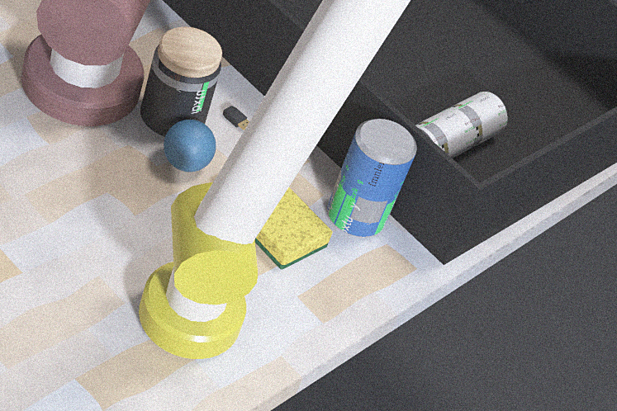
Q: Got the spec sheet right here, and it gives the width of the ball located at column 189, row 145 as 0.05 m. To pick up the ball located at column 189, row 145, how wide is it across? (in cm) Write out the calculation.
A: Actual span = 5.0 cm, as given
No estimate is needed, so the answer is 5.0 cm.
